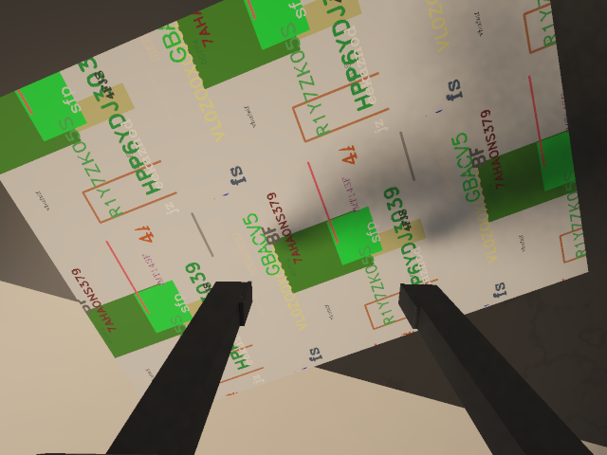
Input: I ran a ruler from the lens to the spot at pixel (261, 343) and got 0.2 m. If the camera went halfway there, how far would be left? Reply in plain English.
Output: That comes to 0.1 m.
